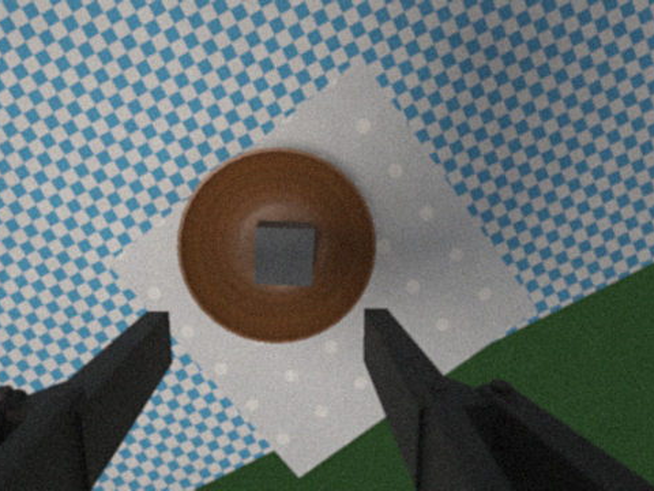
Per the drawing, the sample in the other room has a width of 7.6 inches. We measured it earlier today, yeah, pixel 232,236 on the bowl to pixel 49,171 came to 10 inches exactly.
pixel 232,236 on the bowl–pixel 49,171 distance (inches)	10
